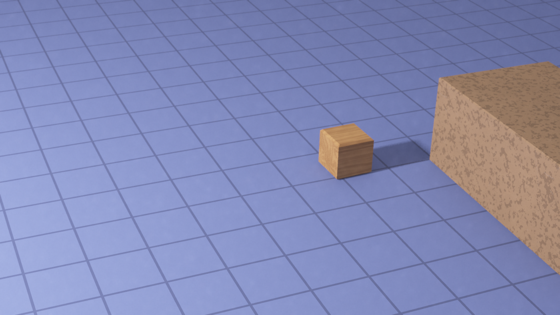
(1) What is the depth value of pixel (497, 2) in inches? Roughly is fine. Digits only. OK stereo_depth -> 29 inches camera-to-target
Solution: 29
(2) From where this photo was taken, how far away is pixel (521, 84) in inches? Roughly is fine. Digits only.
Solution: 19
